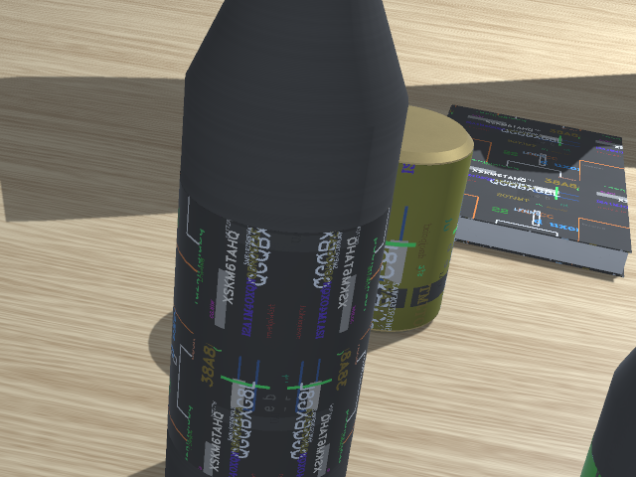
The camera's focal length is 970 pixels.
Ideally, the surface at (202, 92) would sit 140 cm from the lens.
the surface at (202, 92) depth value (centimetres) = 31
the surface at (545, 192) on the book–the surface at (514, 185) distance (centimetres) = 2
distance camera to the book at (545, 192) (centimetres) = 68
